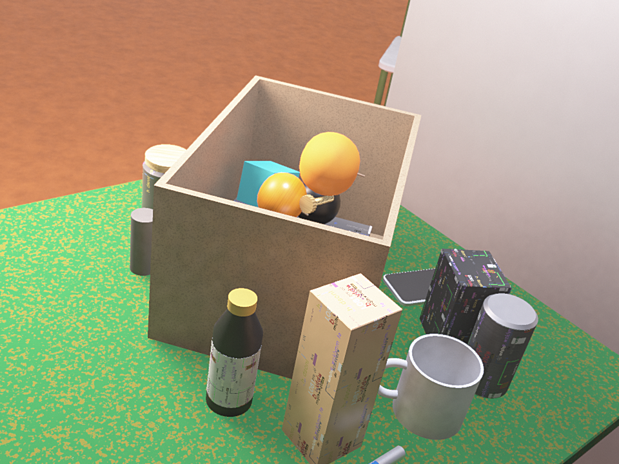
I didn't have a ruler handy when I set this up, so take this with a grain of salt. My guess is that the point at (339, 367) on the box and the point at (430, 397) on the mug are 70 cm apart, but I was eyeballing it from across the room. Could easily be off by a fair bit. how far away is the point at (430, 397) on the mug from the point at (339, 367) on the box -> 16.2 cm
